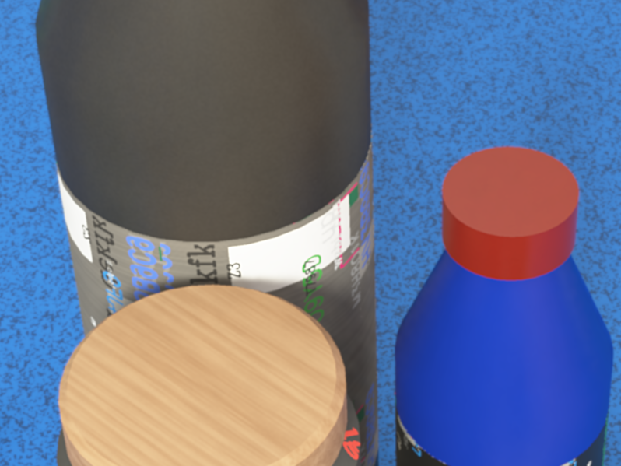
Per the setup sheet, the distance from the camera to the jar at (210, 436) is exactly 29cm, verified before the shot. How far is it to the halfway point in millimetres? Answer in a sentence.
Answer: That comes to 145 mm.
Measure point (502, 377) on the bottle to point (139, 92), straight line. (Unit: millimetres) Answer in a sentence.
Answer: It comes to 74 mm.
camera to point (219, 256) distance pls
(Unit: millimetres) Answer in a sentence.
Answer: The depth is 316 mm.
